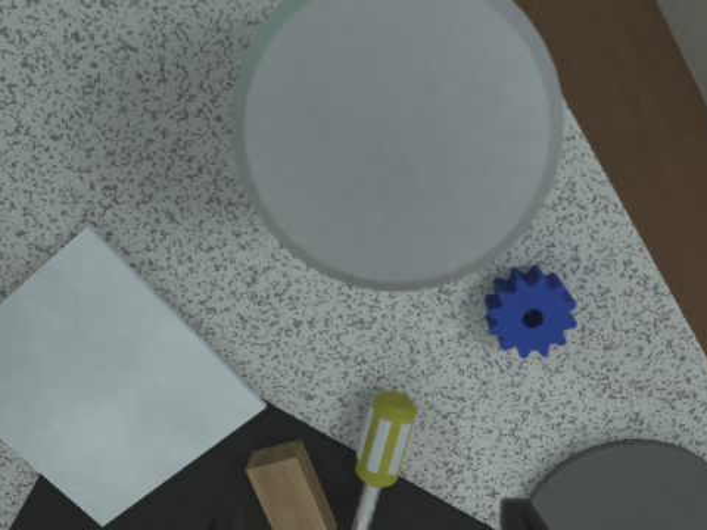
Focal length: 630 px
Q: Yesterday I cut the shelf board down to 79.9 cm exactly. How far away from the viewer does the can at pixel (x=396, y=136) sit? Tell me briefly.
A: I'd say 13.6 cm.
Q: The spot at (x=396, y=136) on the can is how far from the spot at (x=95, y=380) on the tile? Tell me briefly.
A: Straight line: 20.8 cm.
